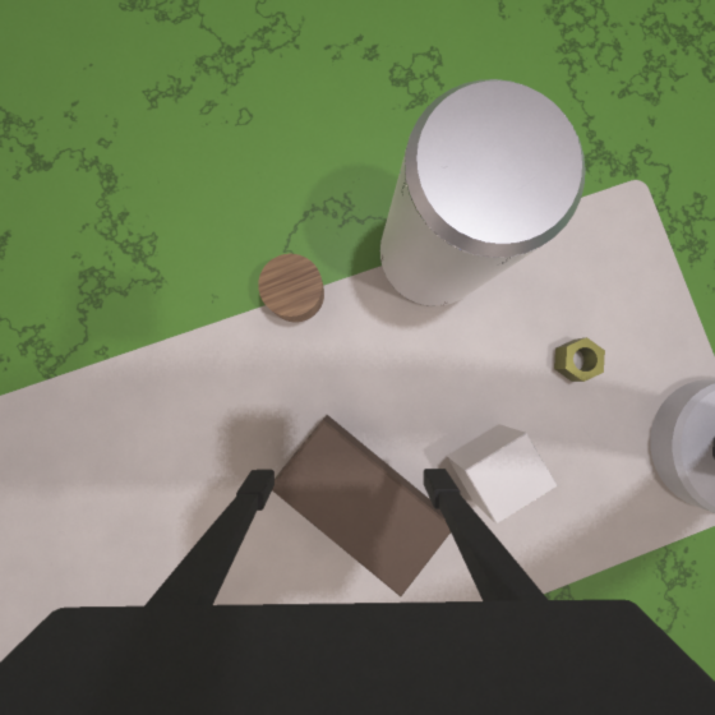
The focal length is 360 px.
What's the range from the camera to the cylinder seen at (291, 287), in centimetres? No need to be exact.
22 centimetres
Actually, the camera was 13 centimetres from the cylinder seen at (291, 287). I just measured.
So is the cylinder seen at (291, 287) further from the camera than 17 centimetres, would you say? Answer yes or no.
no
